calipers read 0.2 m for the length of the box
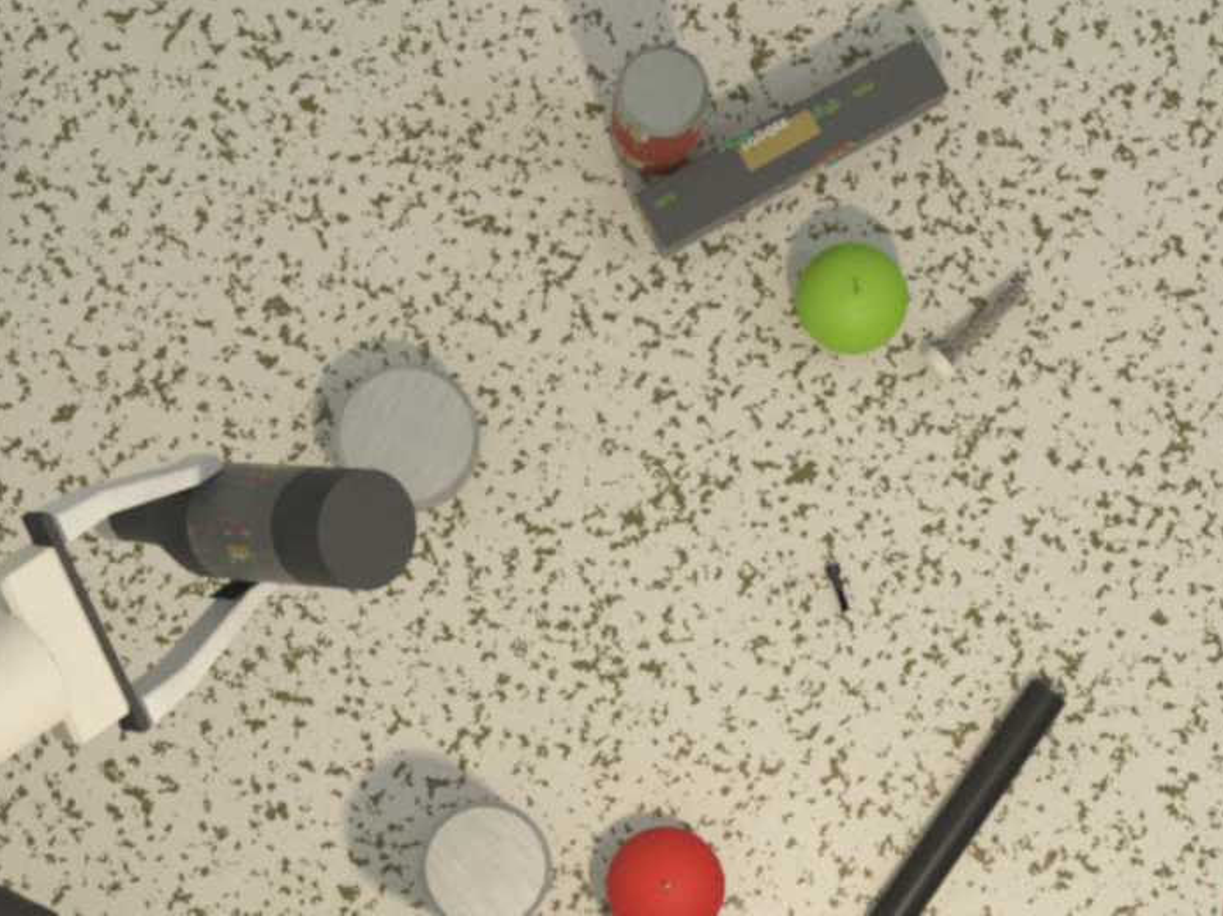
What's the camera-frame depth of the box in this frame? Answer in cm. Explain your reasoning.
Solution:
True size: about 20.0 cm (given)
Opposite edges: (644, 229), (935, 66)
Size in the image = sqrt((935 - 644)^2 + (229 - 66)^2) = 334 px
Focal length: about 4030 px
Distance = focal length * true size / size in the image = 4030 * 20.0 / 334 = 241.3 cm
